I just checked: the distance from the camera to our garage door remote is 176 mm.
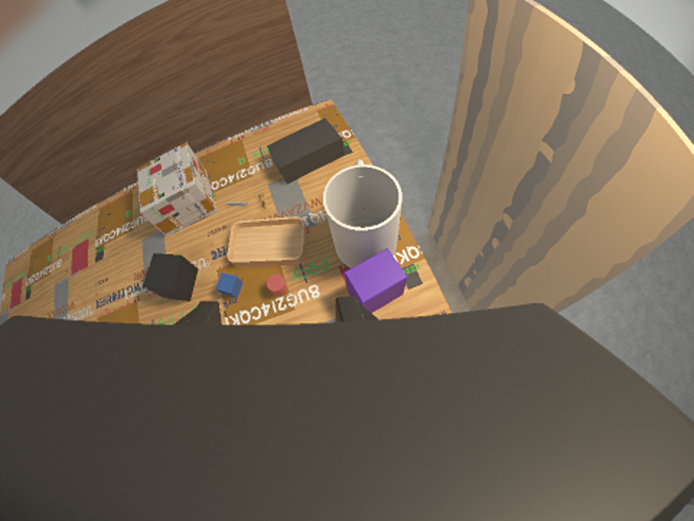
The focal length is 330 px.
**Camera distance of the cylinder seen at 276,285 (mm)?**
412 mm.

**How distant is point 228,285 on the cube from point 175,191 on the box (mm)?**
159 mm.

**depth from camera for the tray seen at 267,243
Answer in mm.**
463 mm.

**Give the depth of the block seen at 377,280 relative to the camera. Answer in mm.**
361 mm.

